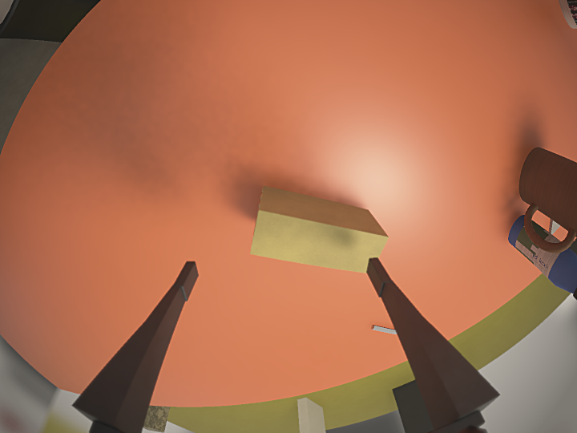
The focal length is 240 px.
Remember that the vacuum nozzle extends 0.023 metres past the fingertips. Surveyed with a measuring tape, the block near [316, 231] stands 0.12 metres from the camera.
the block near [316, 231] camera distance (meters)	0.12
